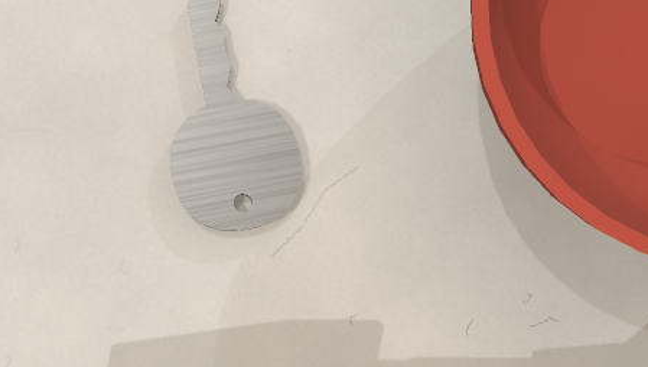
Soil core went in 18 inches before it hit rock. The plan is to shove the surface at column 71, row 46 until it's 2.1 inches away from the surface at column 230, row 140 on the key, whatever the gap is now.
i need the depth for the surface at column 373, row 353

roughly 7 inches

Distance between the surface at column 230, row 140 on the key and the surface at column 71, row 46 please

roughly 1.6 inches

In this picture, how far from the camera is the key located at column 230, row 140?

roughly 6.8 inches

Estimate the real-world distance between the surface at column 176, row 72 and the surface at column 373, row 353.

roughly 2.9 inches

